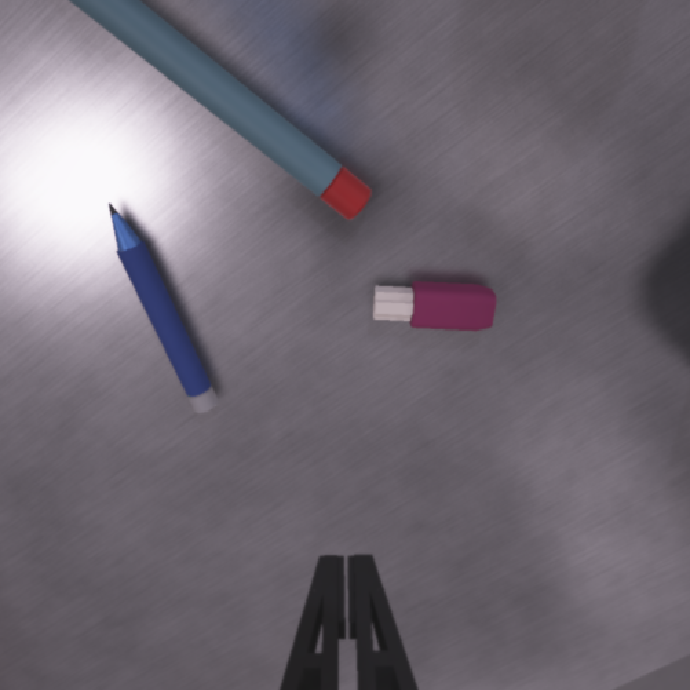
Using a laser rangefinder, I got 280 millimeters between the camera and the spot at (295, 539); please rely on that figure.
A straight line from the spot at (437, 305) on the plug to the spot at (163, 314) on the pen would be 99 millimeters long.
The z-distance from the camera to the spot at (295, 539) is 280 millimeters.
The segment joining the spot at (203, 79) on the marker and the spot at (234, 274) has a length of 68 millimeters.
